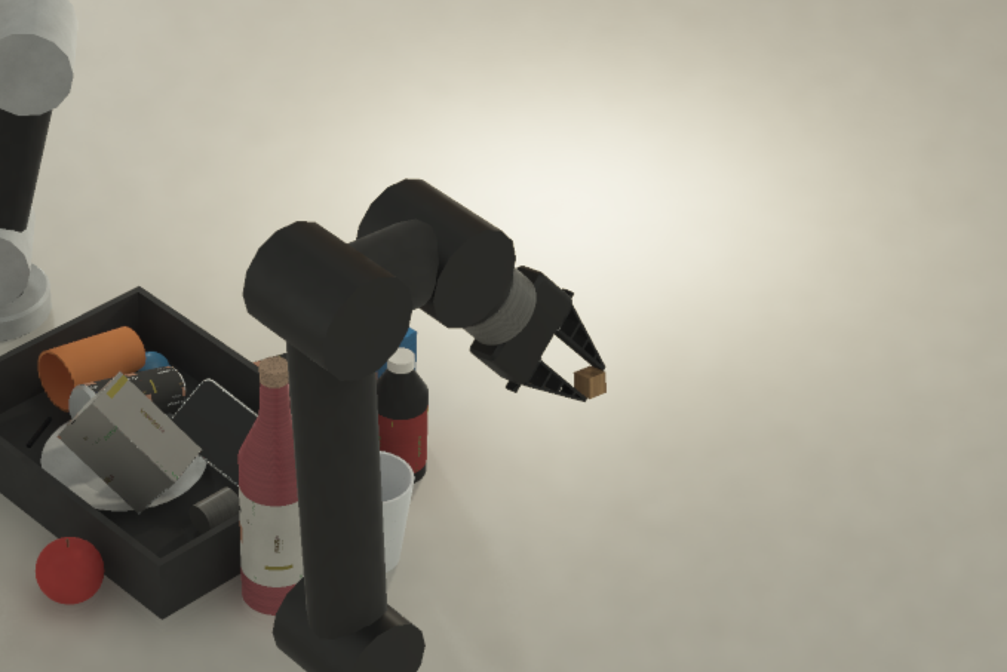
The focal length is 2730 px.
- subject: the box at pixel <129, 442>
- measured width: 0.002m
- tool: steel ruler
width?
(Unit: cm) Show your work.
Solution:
0.002m can't be right, so I'll go by the picture.
Distance ≈ 290.5 cm
Opposite edges: (88, 404), (173, 484)
Apparent size = √((173 − 88)² + (484 − 404)²) = 117 px
Actual size = distance × apparent size ÷ focal length = 290.5 × 117 ÷ 2730 = 12.4 cm
